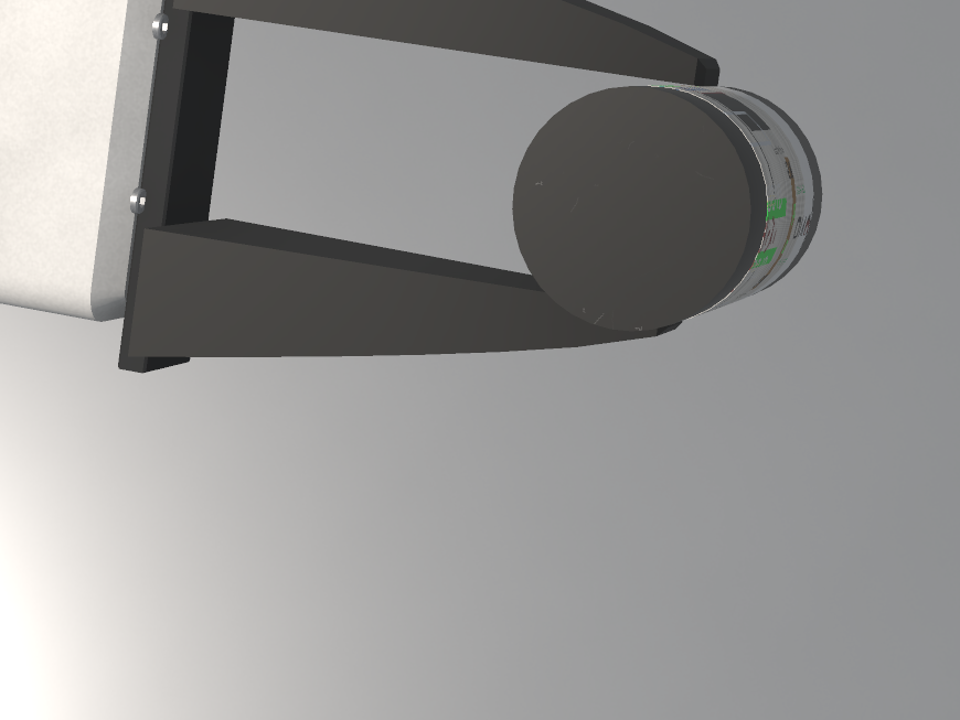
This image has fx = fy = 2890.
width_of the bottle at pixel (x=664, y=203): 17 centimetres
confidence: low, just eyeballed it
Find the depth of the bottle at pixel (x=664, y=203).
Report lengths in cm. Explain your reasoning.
Actual span ≈ 4.1 cm
Endpoints: (667, 86), (667, 324)
Span in pixels = 324 - 86 = 238 px
Distance from the camera = focal length × actual span / span in pixels = 2890 × 4.1 / 238 = 49.8 cm
